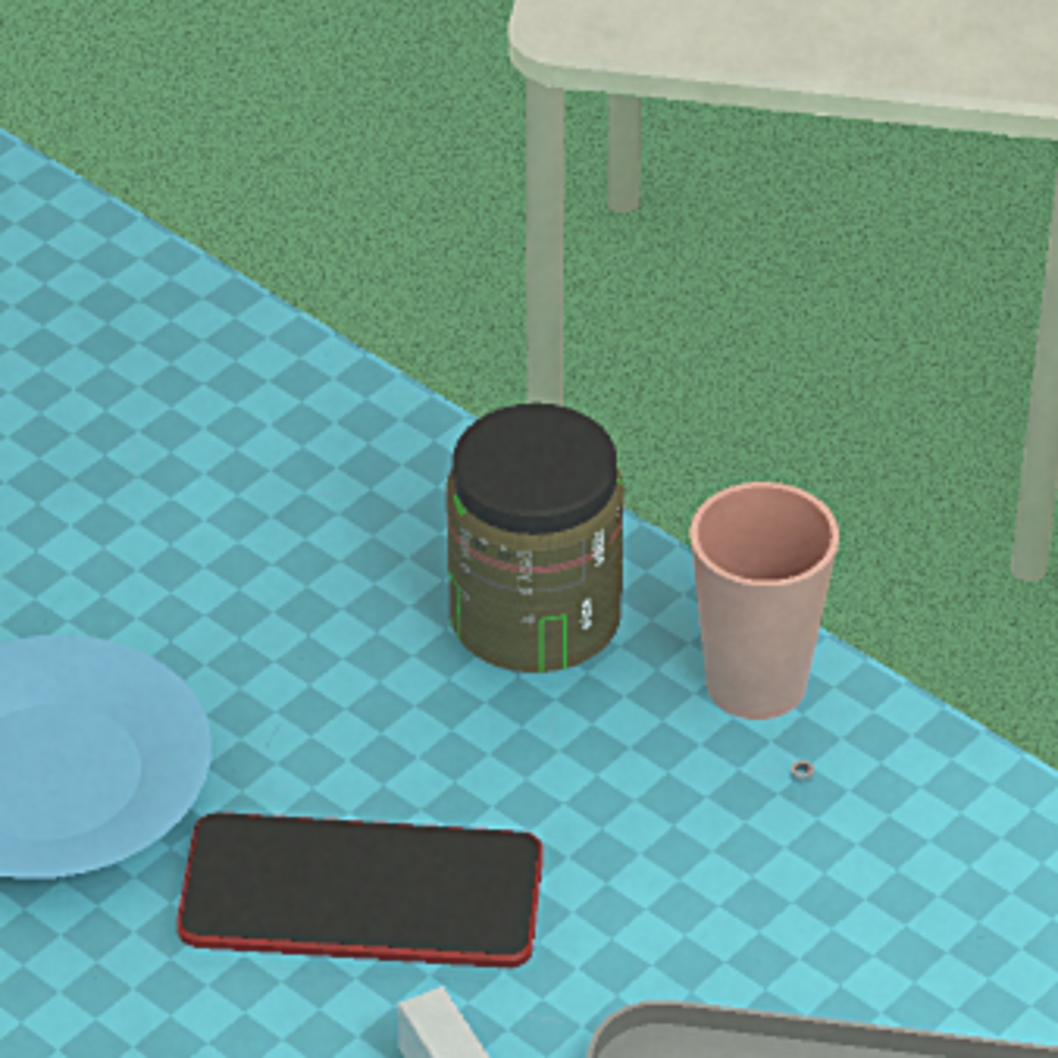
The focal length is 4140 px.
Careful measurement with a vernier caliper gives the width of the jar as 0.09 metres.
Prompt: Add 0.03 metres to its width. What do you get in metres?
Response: 0.12 metres

